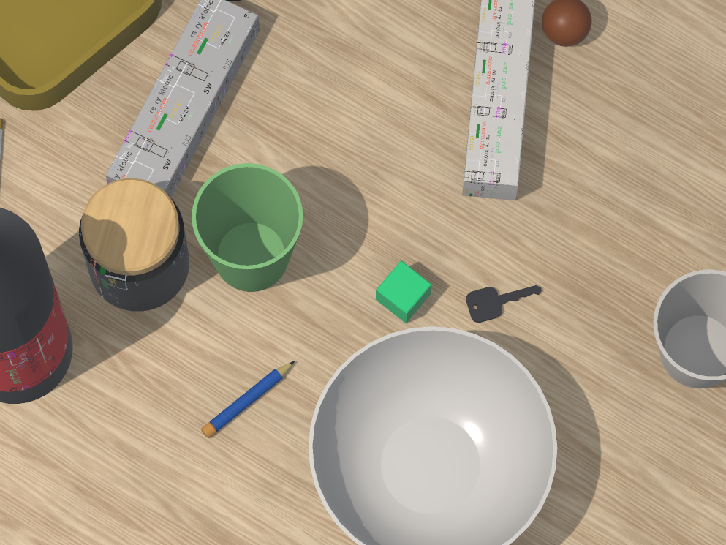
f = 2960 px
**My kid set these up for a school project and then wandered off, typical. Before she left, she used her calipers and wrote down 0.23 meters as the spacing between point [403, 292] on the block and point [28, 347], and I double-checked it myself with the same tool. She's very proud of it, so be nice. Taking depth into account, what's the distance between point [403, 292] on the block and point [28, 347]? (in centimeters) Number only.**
23

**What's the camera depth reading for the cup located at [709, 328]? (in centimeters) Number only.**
172

